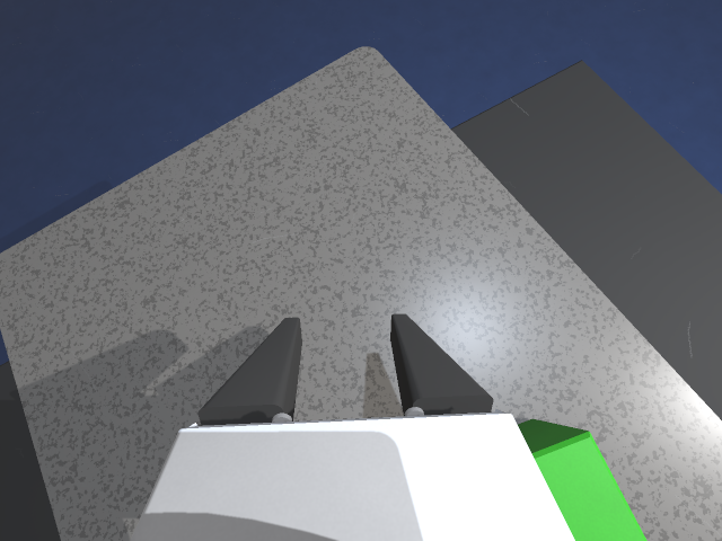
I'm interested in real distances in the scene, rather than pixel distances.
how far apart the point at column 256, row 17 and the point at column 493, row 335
About 1320 millimeters.
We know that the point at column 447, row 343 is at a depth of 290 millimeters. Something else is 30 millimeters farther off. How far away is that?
320 millimeters.
